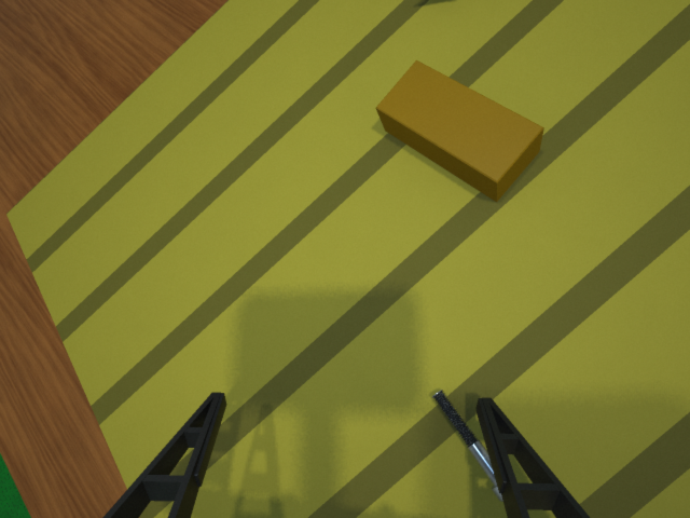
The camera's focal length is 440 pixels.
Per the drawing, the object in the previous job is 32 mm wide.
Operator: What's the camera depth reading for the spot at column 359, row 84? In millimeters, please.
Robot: about 209 mm
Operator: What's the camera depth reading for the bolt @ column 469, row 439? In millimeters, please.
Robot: about 148 mm
